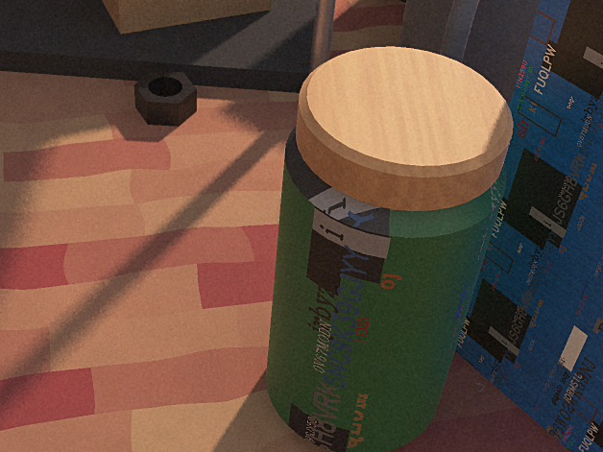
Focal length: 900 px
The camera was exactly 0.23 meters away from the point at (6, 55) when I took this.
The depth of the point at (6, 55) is 0.23 meters.
